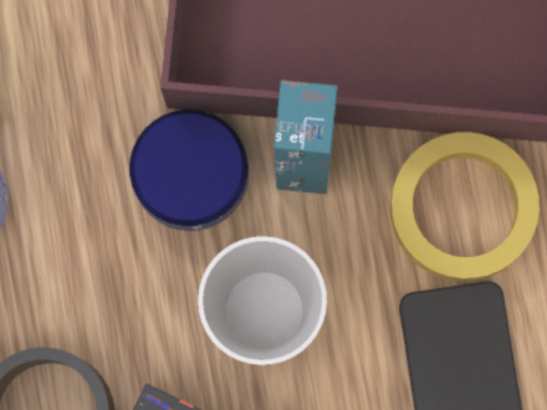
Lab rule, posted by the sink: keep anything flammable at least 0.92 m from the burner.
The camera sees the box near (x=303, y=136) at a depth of 1.24 m.
